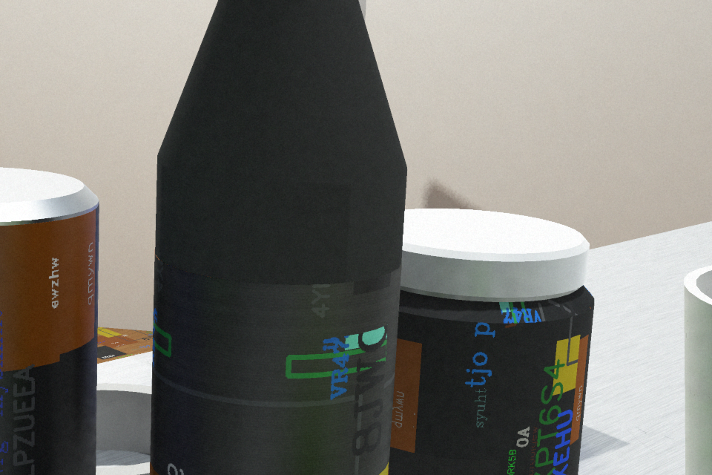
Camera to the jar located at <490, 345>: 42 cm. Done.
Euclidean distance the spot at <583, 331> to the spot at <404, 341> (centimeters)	7
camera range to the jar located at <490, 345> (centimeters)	42
